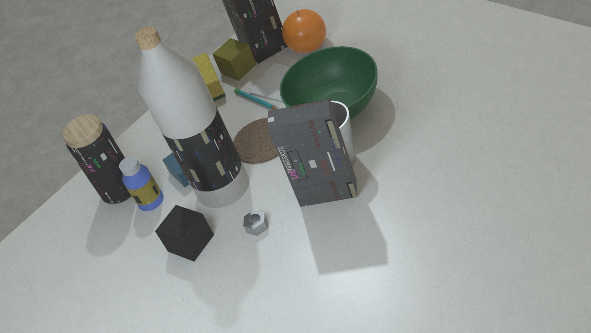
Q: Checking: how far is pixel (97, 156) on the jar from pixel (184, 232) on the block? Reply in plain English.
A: Straight-line distance, pixel (97, 156) on the jar to pixel (184, 232) on the block: 0.198 meters.
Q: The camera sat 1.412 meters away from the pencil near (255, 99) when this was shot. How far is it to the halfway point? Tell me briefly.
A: That would be 0.706 meters.
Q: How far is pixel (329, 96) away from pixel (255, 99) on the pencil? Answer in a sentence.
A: The distance from pixel (255, 99) on the pencil to pixel (329, 96) is 0.134 meters.
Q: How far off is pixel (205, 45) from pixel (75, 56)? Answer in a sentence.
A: In the real scene, pixel (75, 56) and pixel (205, 45) are separated by 0.529 meters, point to point.
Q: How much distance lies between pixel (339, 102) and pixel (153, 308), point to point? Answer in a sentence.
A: Measured point to point, pixel (339, 102) and pixel (153, 308) are 0.403 meters apart.
